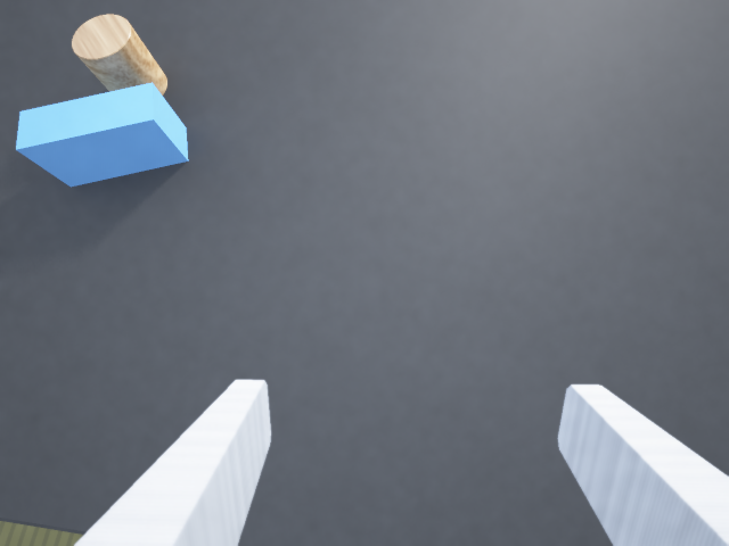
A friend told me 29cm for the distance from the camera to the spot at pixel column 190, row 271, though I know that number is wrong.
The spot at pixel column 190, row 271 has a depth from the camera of 22cm.
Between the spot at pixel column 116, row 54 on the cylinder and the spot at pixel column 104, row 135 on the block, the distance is 5cm.
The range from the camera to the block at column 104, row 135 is 21cm.
